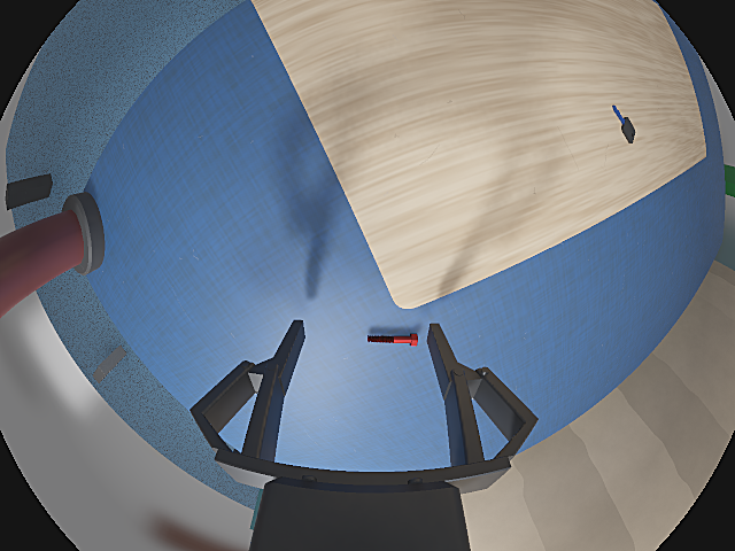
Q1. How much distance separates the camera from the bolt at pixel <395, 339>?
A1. 17.8 centimeters.

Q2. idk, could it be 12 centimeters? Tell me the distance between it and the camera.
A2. 17.8 centimeters.

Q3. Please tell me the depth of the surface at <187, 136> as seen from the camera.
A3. 12.5 centimeters.

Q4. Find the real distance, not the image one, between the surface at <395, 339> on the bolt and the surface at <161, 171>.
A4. 22.5 centimeters.

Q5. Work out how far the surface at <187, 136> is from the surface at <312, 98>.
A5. 9.6 centimeters.

